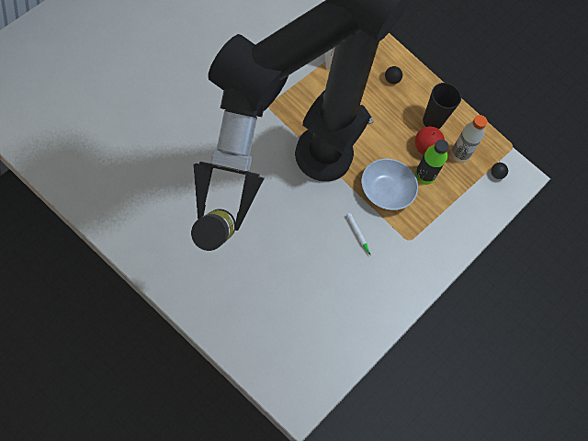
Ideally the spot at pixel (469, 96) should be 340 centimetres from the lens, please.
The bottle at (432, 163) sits 226 centimetres from the camera.
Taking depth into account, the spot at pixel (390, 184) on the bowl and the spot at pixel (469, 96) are 102 centimetres apart.
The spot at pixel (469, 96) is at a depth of 323 centimetres.
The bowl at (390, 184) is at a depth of 232 centimetres.
